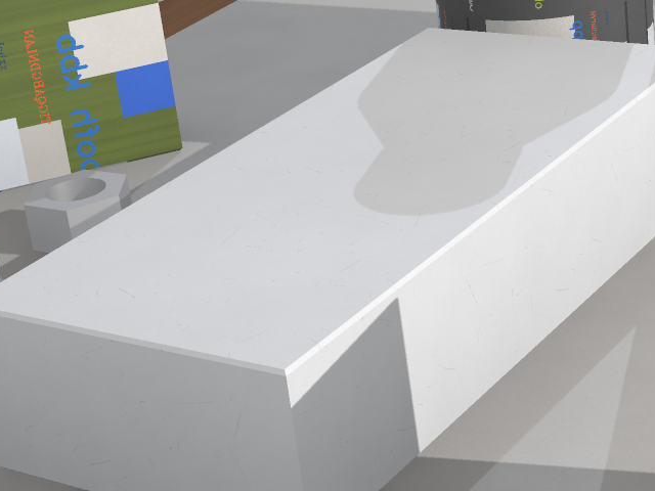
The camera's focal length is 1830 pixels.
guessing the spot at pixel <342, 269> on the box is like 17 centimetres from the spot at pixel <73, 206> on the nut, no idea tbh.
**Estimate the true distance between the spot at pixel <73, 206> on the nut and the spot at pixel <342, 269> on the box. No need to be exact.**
approximately 14 centimetres

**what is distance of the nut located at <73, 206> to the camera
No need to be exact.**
approximately 48 centimetres

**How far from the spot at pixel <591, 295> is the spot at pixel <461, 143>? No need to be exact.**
approximately 5 centimetres

